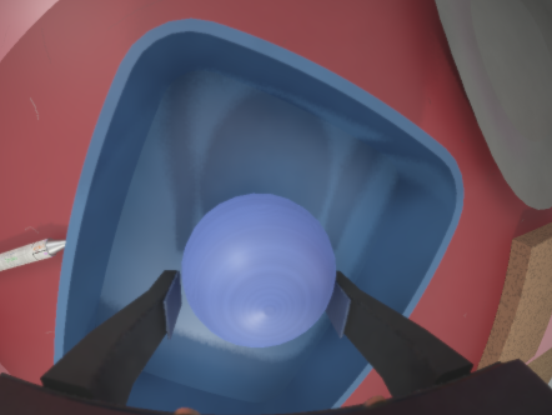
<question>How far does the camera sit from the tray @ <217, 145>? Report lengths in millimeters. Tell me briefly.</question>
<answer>118 millimetres.</answer>
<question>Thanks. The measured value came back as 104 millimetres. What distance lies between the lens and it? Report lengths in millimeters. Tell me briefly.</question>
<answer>It's 104 millimetres, as stated.</answer>
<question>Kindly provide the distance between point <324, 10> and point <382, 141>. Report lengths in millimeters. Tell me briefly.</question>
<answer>I get 65 millimetres.</answer>
